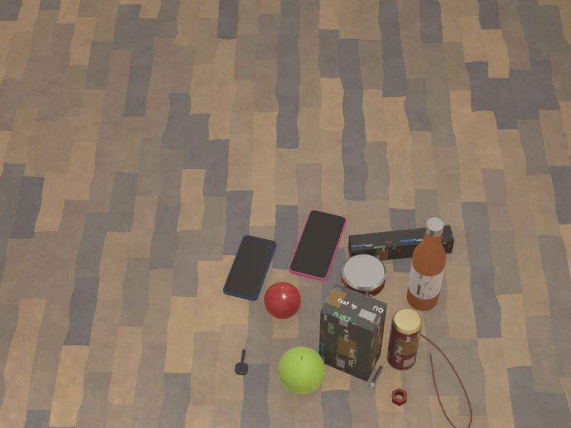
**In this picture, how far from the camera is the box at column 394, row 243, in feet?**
Around 6.7 feet.

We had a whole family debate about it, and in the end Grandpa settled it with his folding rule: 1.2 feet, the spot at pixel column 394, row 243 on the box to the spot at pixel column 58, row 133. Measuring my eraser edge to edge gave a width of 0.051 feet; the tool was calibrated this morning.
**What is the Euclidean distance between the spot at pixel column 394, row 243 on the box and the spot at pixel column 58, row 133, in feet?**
1.2 feet.

